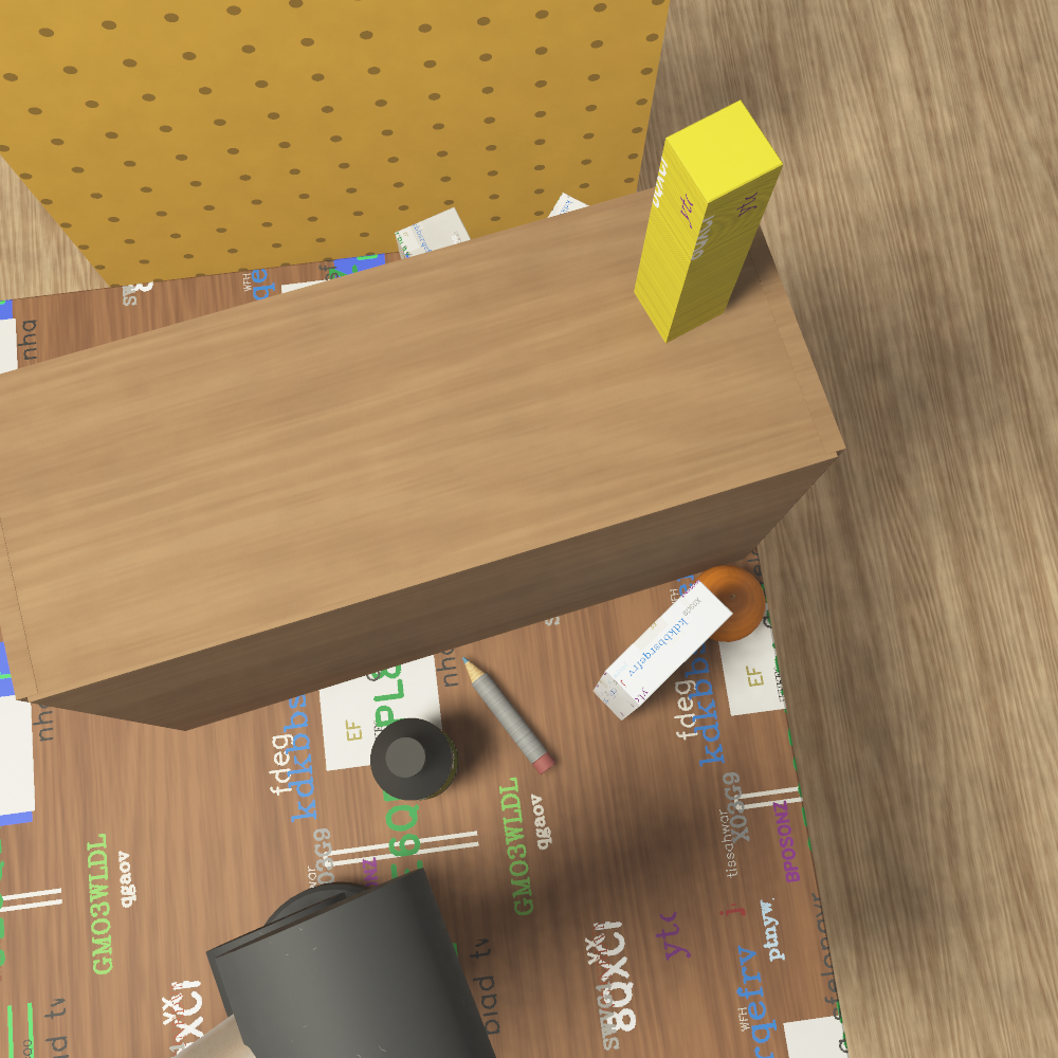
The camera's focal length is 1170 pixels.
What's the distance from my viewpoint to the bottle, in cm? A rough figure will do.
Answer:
89 centimetres
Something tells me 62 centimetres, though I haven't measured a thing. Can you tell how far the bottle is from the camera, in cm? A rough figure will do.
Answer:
89 centimetres
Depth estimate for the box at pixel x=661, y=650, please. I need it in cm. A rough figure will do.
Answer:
86 centimetres
